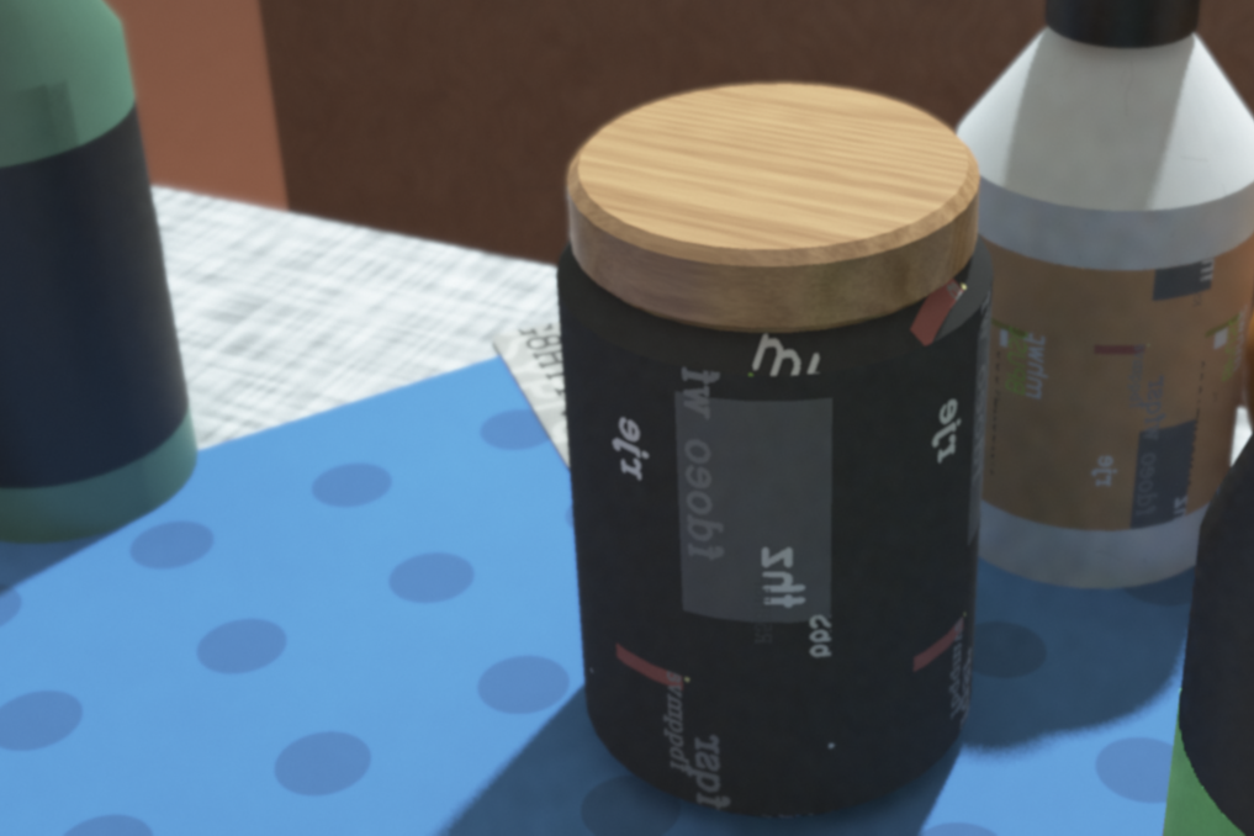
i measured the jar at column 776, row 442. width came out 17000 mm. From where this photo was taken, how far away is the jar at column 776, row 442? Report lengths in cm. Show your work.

17000 mm can't be right, so I'll go by the picture.
True span ≈ 7.3 cm
Opposite edges: (568, 465), (984, 436)
Span in pixels = √((984 - 568)² + (465 - 436)²) = 417 px
Focal length ≈ 2090 px
Depth = focal length · true span / span in pixels = 2090 · 7.3 / 417 = 36.6 cm
